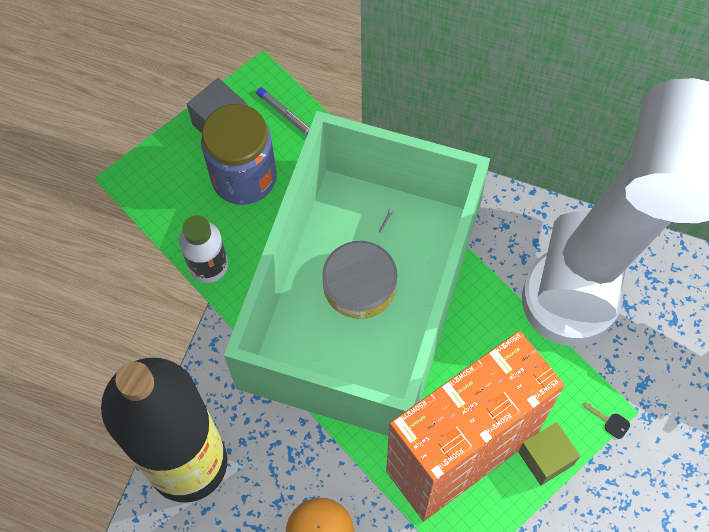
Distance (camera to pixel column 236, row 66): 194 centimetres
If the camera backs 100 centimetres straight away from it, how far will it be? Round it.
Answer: 294 centimetres
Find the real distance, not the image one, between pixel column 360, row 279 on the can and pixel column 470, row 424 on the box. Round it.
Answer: 22 centimetres
